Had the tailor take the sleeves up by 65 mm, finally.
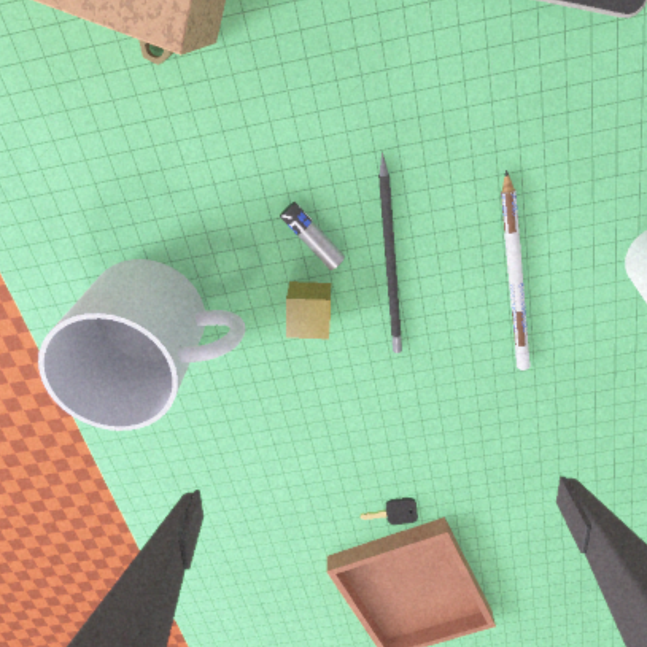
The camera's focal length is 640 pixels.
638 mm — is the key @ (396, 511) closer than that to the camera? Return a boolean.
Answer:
true
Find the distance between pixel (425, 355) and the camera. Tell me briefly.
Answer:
Looks like 478 mm.
